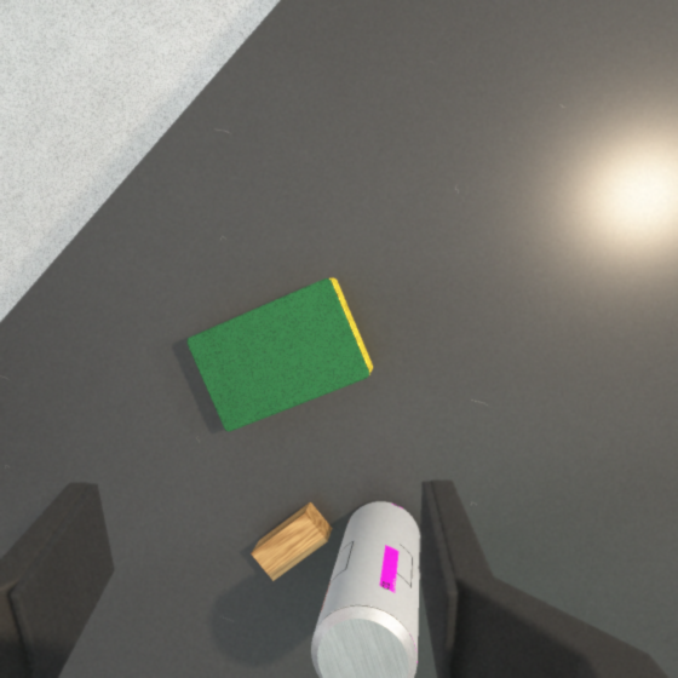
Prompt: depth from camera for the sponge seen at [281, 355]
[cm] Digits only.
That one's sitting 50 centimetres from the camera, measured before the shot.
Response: 50

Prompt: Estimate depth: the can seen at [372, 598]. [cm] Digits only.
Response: 37.8

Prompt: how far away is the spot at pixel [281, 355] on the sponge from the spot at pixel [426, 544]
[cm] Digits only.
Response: 36.2

